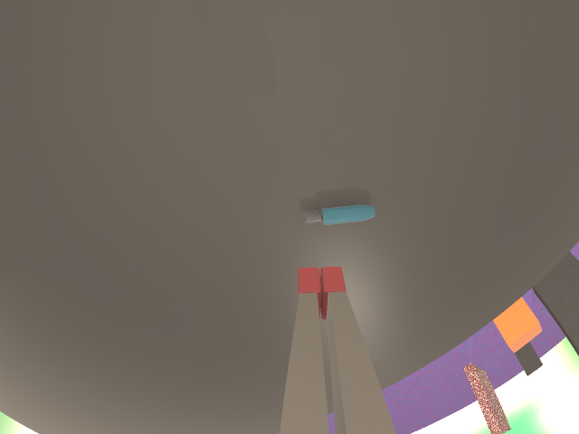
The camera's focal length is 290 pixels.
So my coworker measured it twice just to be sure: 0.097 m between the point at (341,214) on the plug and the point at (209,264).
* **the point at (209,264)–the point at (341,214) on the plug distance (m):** 0.097
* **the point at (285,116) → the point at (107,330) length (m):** 0.262
